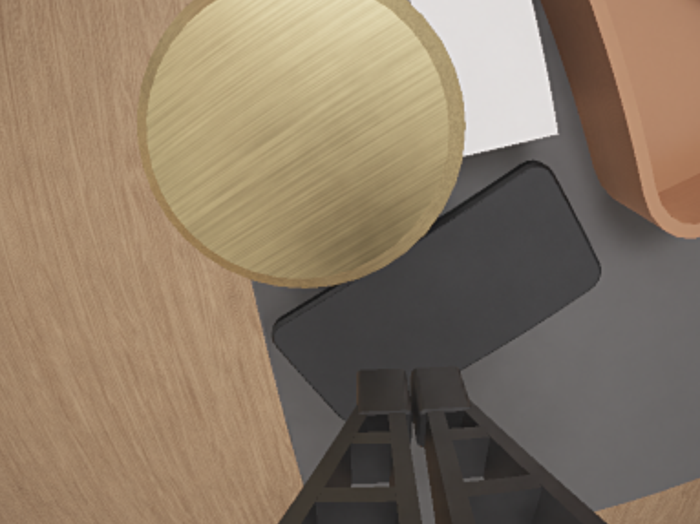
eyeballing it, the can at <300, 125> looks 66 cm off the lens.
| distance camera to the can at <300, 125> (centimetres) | 9 |
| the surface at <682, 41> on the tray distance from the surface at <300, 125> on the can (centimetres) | 21 |
